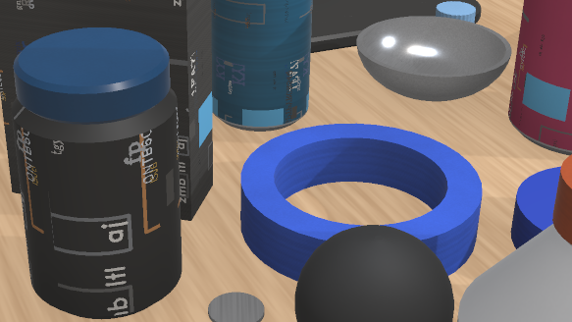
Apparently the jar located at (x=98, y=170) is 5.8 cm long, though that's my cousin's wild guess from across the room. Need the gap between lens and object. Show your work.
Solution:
Real size ≈ 11.3 cm
Edge pixels: (91, 27), (102, 318)
Size in pixels = sqrt((102 - 91)^2 + (318 - 27)^2) = 291 px
Focal length ≈ 1080 px
Depth = focal length * real size / size in pixels = 1080 * 11.3 / 291 = 41.9 cm
